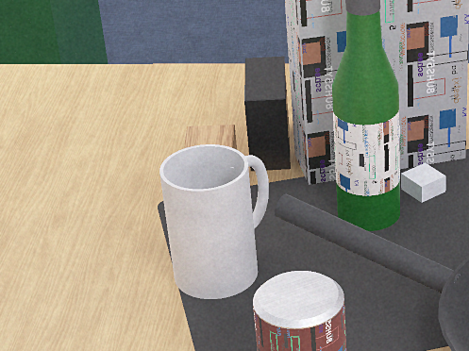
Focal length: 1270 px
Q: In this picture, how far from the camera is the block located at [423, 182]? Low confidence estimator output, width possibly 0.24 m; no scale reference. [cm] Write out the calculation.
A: Actual size: about 4.1 cm
Edges: (404, 191), (442, 173)
Apparent size = sqrt((442 - 404)^2 + (191 - 173)^2) = 42 px
Depth = focal length * actual size / apparent size = 1270 * 4.1 / 42 = 124.0 cm
